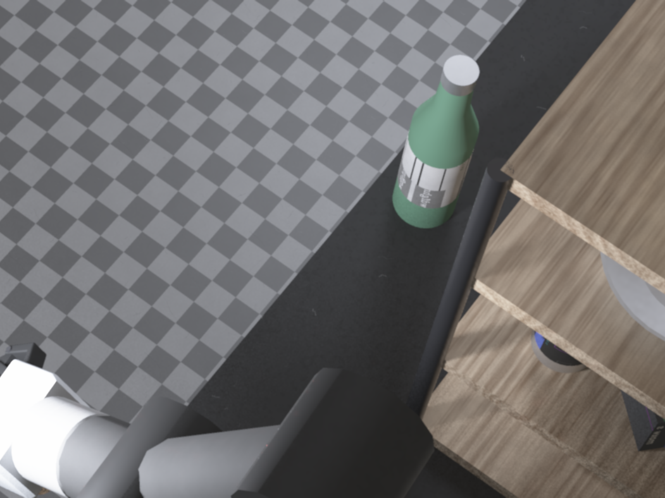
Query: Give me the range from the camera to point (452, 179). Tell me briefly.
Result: Roughly 1.6 metres from the viewpoint.
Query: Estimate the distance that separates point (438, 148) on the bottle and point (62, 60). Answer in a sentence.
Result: They're about 1.2 metres apart.
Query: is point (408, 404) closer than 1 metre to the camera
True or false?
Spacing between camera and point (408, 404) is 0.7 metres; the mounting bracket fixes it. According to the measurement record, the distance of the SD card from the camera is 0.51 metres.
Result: True.
